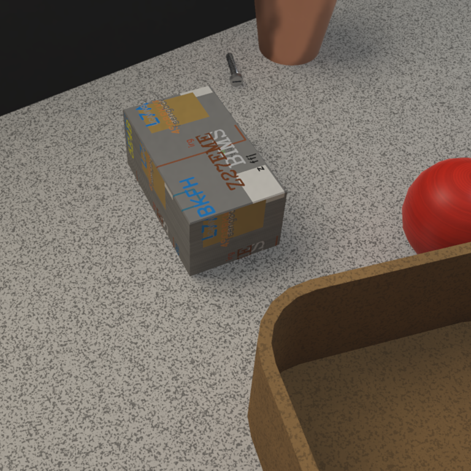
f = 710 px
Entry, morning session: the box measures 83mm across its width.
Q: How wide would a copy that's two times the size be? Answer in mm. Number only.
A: 166
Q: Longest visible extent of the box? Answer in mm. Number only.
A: 127
